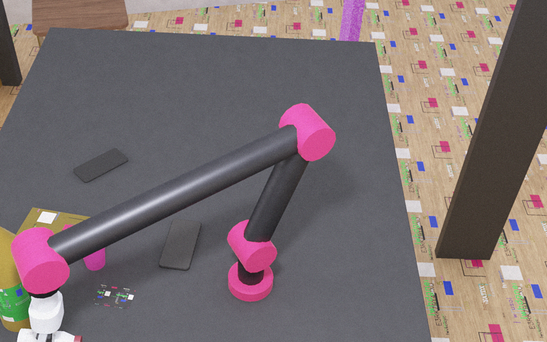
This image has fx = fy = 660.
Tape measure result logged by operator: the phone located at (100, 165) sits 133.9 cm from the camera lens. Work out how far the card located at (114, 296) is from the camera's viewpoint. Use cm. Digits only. 111.6
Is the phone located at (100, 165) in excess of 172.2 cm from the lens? Nope
